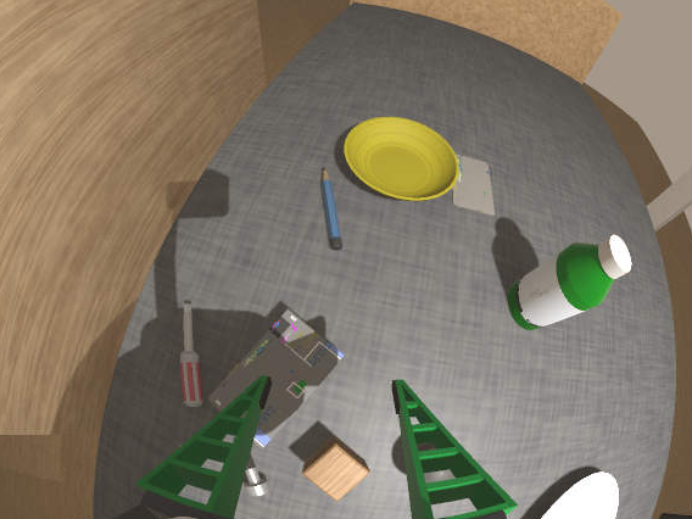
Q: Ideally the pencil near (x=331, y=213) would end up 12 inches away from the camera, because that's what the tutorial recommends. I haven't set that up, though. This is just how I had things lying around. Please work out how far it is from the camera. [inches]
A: Approximately 10.3 inches.
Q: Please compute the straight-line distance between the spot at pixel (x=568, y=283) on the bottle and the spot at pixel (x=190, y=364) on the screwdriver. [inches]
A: Roughly 11.8 inches in a straight line.
